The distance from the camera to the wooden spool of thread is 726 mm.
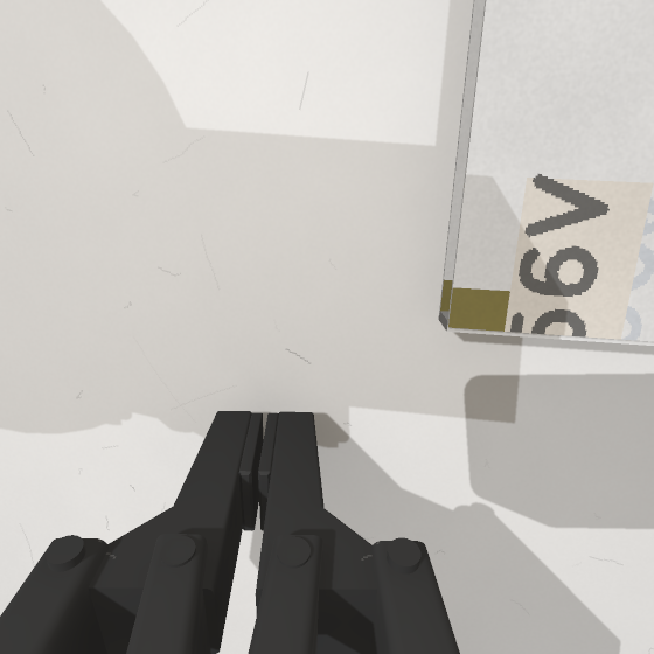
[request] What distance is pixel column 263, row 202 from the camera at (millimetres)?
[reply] 93
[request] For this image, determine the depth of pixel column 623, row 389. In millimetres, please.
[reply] 95
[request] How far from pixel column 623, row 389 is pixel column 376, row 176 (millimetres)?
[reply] 67
